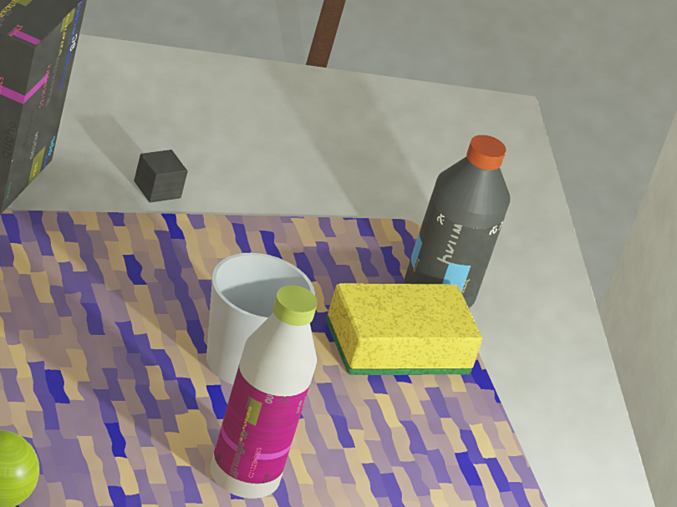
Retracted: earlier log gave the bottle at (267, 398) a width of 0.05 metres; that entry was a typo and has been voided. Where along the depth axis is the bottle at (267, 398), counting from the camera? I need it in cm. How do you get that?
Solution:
Actual size ≈ 5.4 cm
Edges: (234, 381), (304, 401)
Size in the image = √((304 − 234)² + (401 − 381)²) = 73 px
Focal length ≈ 2720 px
Depth = focal length × actual size ÷ size in the image = 2720 × 5.4 ÷ 73 = 201.2 cm
